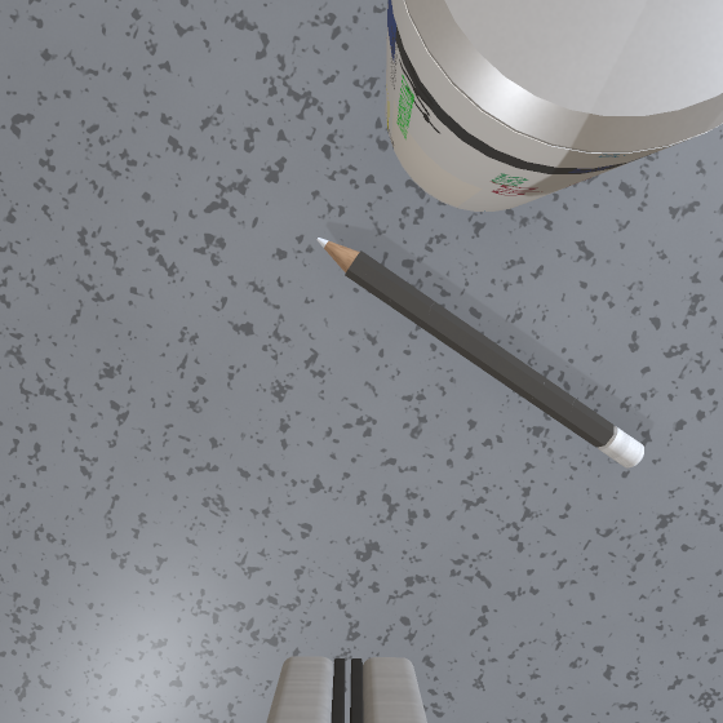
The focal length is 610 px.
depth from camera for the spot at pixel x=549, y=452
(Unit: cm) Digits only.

21.8

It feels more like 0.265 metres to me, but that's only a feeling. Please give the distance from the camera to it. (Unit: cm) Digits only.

21.8

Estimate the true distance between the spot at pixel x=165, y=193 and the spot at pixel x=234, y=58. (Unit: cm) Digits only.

5

